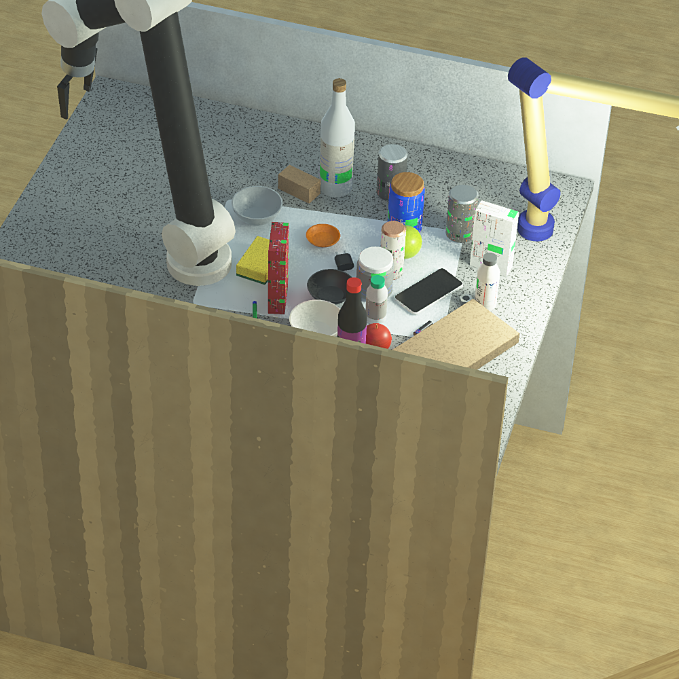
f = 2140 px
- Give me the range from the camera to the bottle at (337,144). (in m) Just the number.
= 4.8
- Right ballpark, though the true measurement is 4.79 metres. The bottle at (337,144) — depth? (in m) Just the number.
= 4.79
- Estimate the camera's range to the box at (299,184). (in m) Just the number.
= 4.86
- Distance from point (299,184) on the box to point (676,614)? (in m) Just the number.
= 1.4
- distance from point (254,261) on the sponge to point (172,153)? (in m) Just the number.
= 0.34
